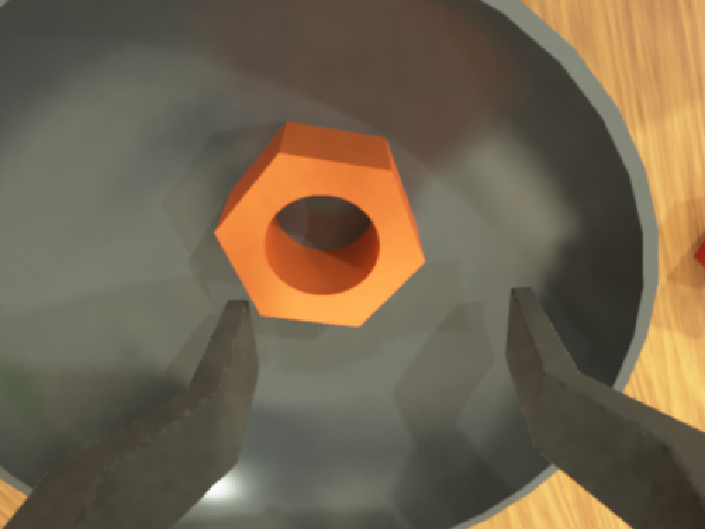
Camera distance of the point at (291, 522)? The distance from the camera to the point at (291, 522) is 168 millimetres.
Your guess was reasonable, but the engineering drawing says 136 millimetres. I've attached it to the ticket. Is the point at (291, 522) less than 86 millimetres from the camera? no
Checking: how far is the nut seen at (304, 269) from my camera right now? The range from the camera to the nut seen at (304, 269) is 114 millimetres.
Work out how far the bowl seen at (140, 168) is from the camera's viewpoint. Seen from the camera, the bowl seen at (140, 168) lies at a depth of 113 millimetres.
